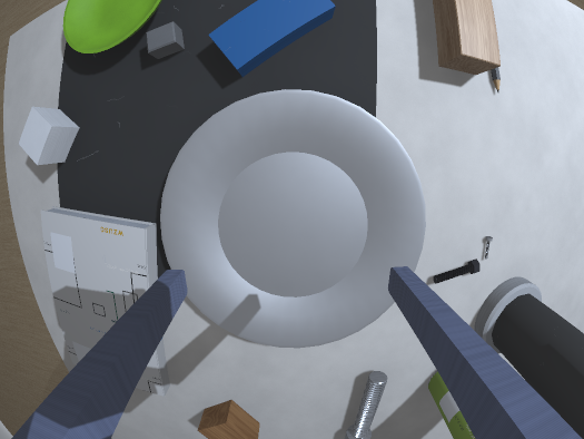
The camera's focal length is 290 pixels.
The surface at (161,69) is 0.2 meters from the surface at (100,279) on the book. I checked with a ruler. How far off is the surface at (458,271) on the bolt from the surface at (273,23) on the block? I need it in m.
Straight line: 0.264 meters.

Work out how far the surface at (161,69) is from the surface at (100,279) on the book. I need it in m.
No need to estimate: it's 0.2 meters.

